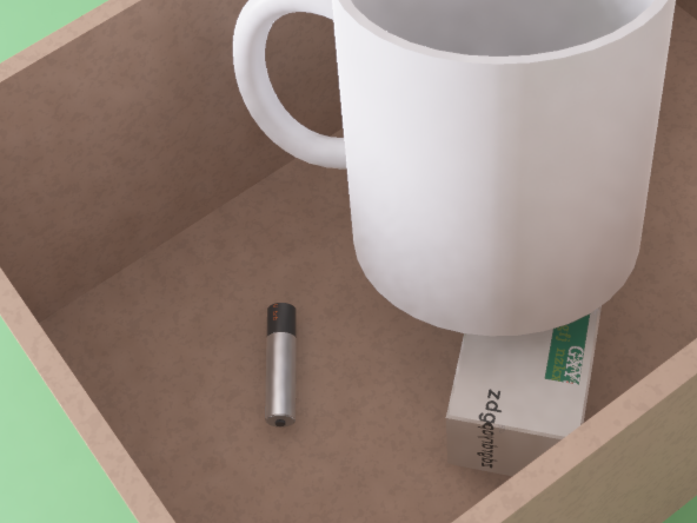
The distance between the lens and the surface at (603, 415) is 0.289 m.
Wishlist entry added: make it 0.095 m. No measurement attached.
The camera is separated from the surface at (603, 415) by 0.289 m.
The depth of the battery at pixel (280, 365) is 0.422 m.
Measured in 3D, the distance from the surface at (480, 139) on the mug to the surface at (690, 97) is 0.197 m.
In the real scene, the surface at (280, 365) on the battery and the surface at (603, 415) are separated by 0.157 m, point to point.
